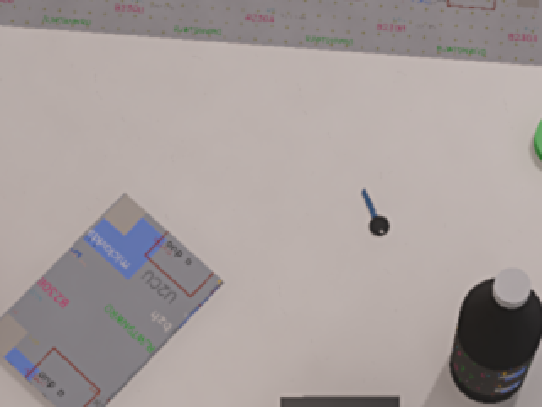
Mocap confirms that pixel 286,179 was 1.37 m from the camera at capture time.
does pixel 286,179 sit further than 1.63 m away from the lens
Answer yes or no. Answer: No.
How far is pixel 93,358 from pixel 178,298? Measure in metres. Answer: 0.08 m.
